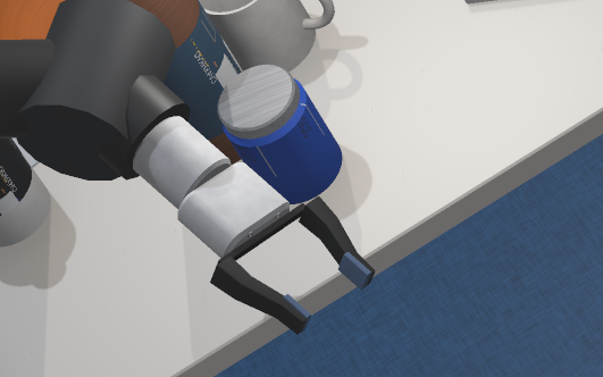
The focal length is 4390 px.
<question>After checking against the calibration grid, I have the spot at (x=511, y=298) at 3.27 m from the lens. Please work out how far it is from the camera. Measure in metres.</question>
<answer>3.27 m</answer>
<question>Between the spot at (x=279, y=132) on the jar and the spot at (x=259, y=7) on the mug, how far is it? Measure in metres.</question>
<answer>0.12 m</answer>
